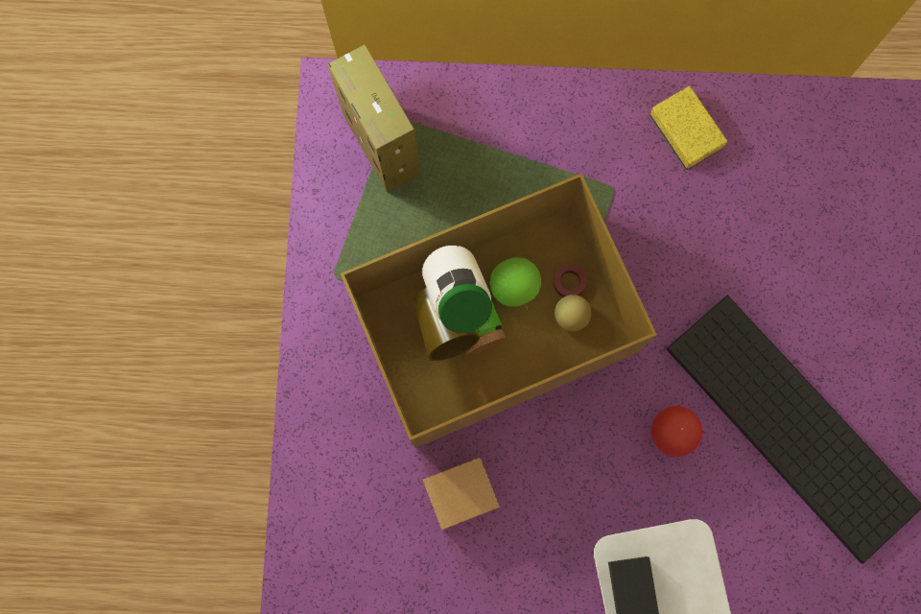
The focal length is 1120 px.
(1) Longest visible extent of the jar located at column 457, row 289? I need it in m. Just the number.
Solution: 0.13
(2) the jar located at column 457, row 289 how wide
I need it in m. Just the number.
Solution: 0.08
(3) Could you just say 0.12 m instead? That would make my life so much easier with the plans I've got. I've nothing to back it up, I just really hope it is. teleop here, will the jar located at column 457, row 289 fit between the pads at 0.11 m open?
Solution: yes
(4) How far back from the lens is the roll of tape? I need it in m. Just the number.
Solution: 1.76
